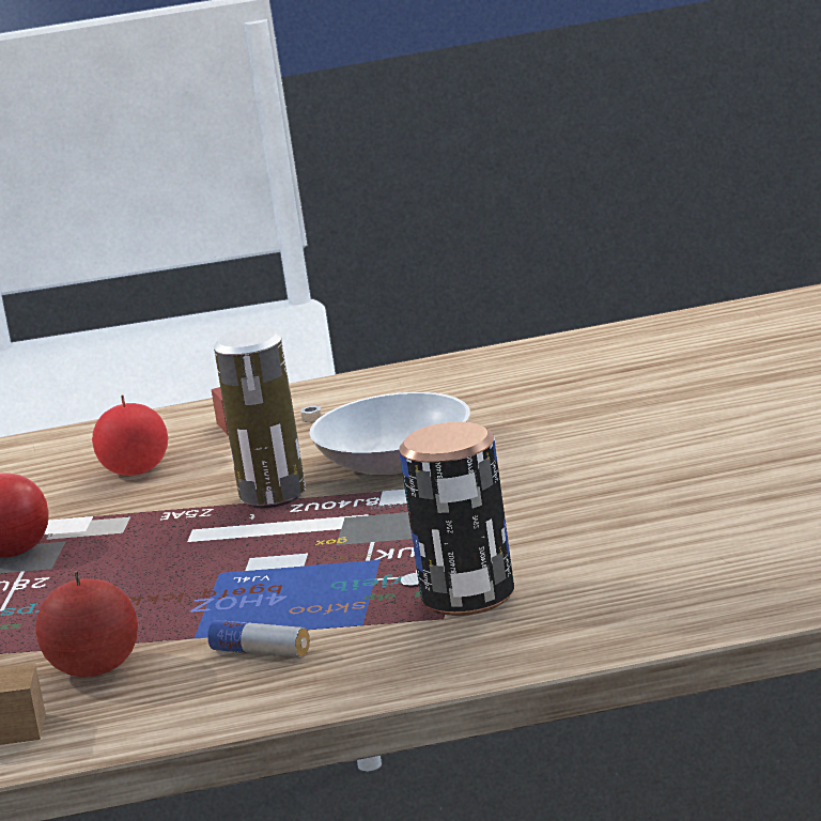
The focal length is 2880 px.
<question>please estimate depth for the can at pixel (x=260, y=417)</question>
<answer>Roughly 7.3 ft</answer>
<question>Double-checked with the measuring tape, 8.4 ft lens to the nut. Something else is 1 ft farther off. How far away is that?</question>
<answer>9.4 ft</answer>
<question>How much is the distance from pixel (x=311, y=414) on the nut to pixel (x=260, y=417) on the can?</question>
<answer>Roughly 0.7 ft</answer>
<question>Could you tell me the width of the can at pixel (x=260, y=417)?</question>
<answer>Roughly 0.2 ft</answer>
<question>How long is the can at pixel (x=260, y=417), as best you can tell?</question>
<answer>Roughly 0.5 ft</answer>
